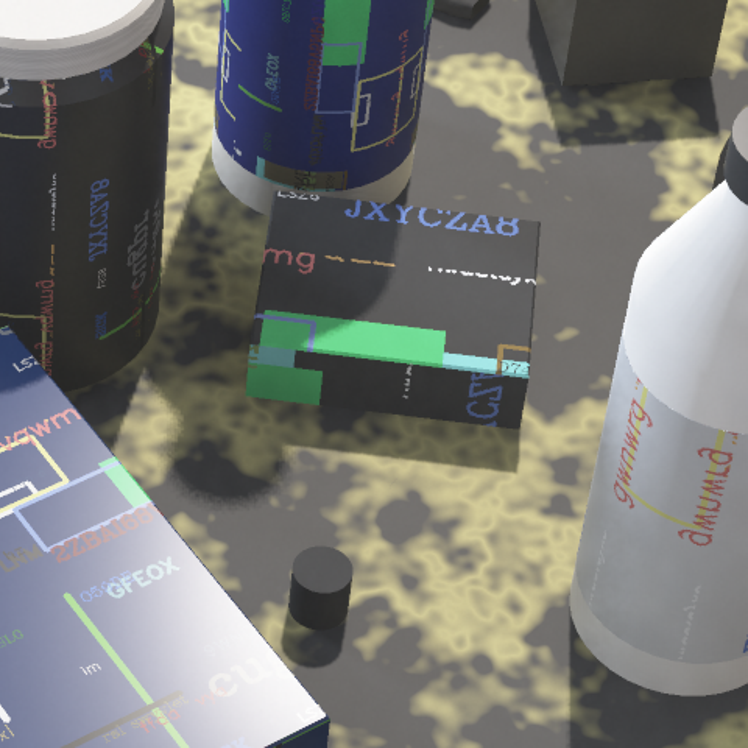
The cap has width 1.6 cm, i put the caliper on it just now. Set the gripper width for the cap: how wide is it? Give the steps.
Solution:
Real size = 1.6 cm, as given
So the width is 1.6 cm.
